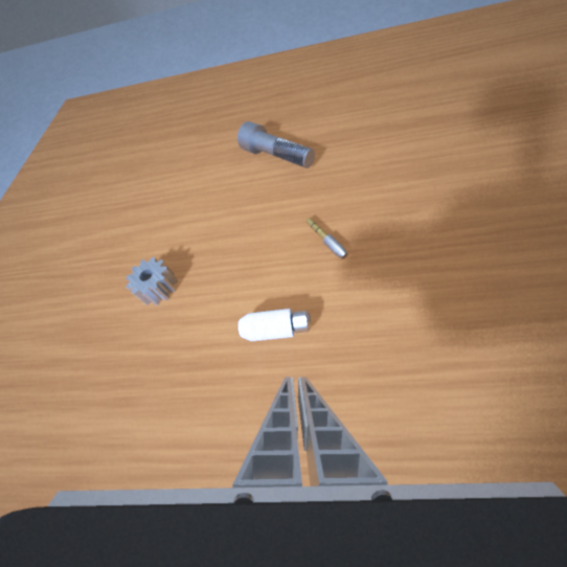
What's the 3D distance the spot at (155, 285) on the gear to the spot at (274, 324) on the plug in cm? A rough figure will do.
11 centimetres

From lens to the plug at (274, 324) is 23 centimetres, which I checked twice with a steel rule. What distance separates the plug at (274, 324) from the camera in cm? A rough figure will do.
23 centimetres

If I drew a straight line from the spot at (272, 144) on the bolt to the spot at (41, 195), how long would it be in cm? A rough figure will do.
32 centimetres

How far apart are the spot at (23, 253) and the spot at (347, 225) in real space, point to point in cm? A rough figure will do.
37 centimetres

